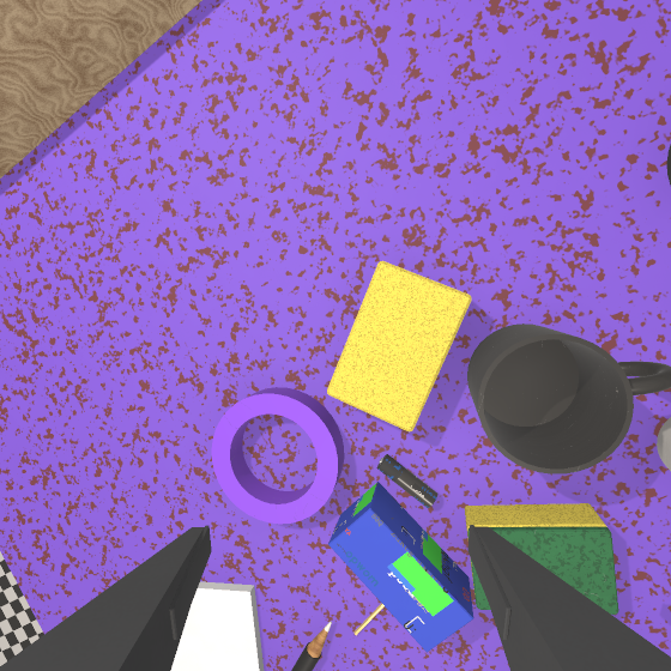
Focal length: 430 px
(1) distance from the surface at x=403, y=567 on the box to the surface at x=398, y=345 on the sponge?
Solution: Approximately 16 cm.
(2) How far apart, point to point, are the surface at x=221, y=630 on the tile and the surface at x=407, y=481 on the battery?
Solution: Approximately 23.4 cm.
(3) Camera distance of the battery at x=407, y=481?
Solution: Approximately 33.6 cm.
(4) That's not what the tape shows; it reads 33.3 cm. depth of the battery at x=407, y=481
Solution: 33.3 cm.
